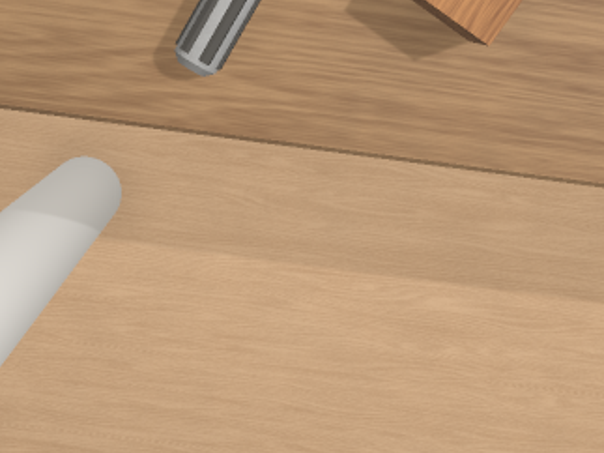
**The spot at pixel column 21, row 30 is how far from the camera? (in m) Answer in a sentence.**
In camera coordinates, the spot at pixel column 21, row 30 has a depth of 0.353 m.

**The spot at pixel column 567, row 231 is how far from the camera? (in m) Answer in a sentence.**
The spot at pixel column 567, row 231 has a depth from the camera of 1.194 m.

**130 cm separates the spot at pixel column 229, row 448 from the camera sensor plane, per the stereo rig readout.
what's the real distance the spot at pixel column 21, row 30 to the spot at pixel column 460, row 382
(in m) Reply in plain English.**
Straight-line distance, the spot at pixel column 21, row 30 to the spot at pixel column 460, row 382: 1.019 m.

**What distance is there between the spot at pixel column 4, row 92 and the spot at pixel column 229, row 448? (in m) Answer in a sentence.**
Going straight from the spot at pixel column 4, row 92 to the spot at pixel column 229, row 448 covers 0.996 m.

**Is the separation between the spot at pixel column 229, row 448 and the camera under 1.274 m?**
no

